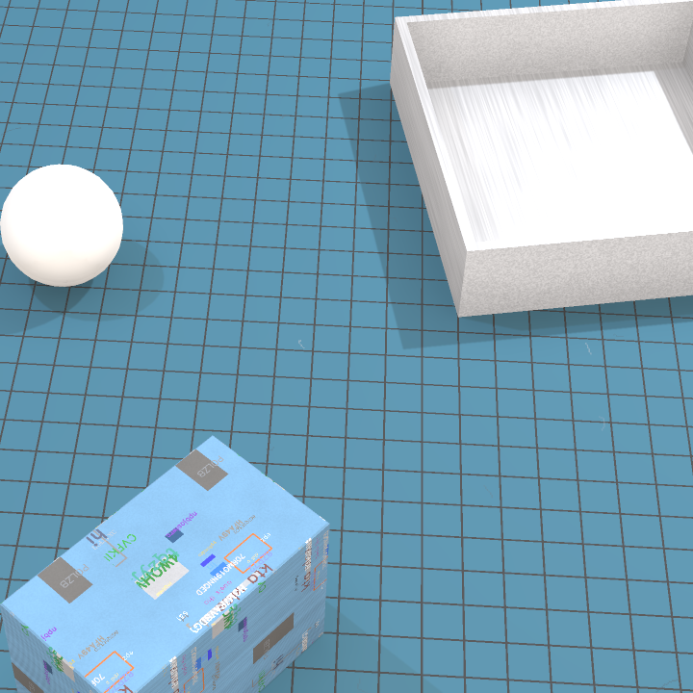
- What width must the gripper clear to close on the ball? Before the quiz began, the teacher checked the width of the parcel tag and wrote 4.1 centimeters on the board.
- 6.5 centimeters
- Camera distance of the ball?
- 86.5 centimeters
